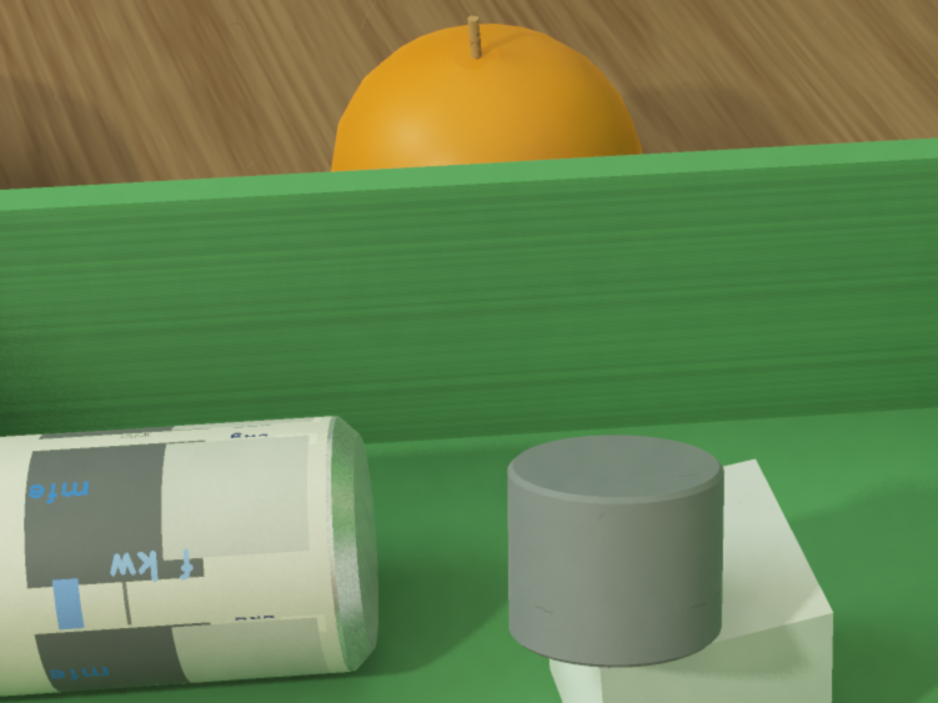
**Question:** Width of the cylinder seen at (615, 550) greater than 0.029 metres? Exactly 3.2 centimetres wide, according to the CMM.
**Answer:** Yes.

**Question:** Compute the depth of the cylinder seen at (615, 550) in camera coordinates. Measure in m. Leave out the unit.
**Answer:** 0.371

